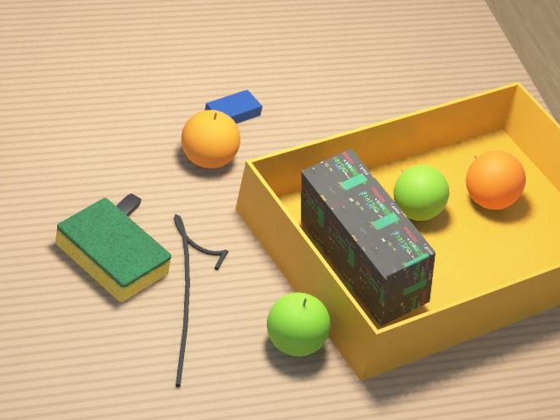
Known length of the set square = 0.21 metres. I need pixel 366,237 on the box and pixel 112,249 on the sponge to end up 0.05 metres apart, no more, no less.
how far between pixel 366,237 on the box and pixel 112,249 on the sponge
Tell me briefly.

I get 0.26 metres.

